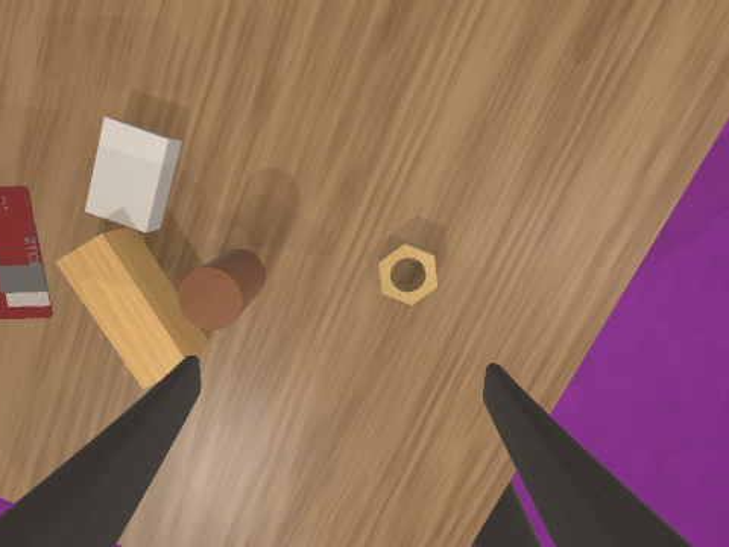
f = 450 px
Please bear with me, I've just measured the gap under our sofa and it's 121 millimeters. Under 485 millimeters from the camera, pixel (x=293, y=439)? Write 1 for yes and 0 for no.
1

